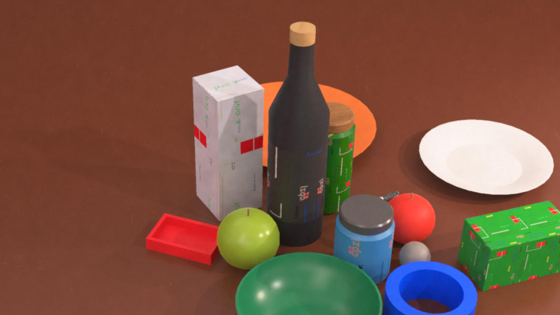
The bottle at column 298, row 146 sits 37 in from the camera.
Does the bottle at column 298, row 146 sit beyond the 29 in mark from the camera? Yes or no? yes
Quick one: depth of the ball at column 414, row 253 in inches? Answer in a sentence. The range from the camera to the ball at column 414, row 253 is 38 in.
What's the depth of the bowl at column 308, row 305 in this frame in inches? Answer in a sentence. Seen from the camera, the bowl at column 308, row 305 lies at a depth of 36.8 in.
